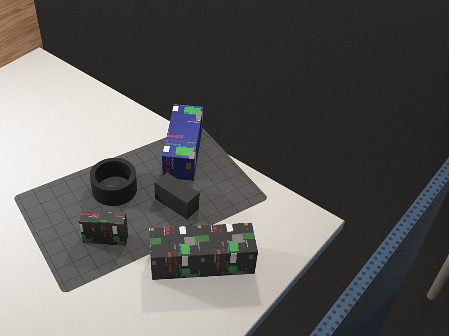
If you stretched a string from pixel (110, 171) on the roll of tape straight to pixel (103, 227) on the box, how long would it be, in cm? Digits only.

19

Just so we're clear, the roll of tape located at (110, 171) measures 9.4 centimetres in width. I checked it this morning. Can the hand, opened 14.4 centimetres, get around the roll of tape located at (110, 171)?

yes

